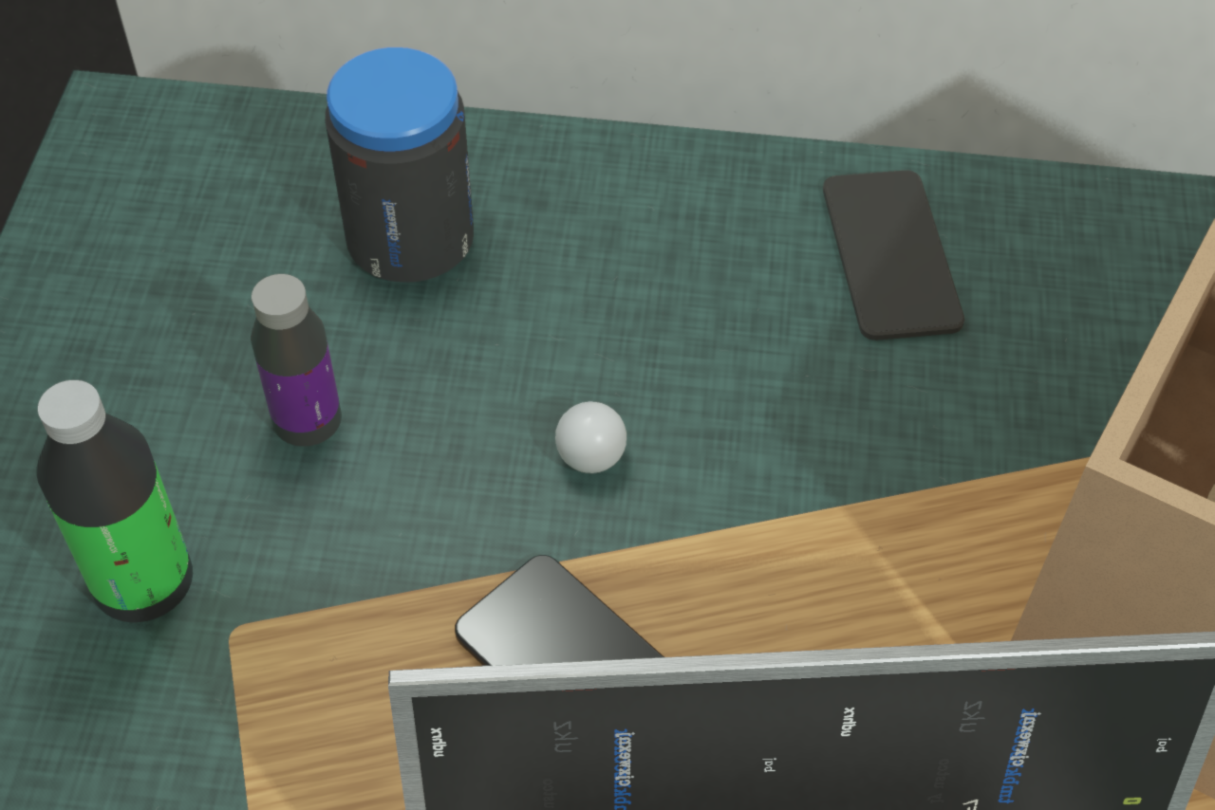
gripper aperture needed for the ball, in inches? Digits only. 1.6
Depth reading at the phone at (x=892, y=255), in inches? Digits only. 44
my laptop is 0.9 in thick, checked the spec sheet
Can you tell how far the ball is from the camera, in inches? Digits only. 39
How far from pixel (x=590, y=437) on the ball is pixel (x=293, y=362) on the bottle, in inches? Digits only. 7
